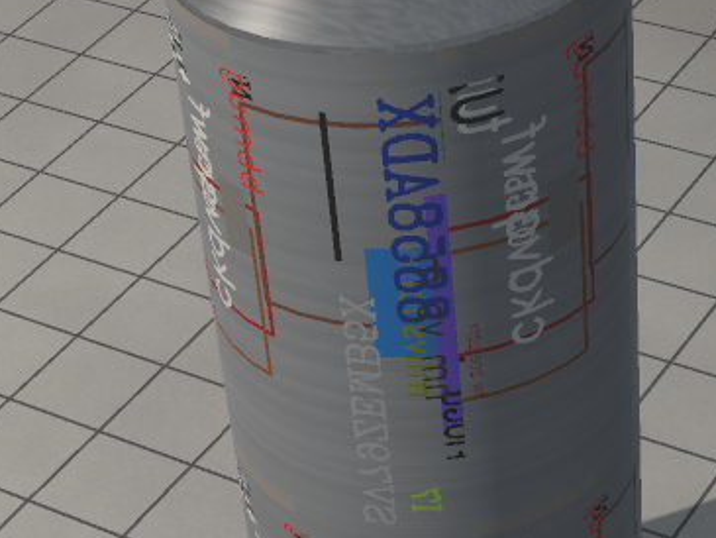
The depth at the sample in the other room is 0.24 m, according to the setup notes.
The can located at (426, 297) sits 0.268 m from the camera.
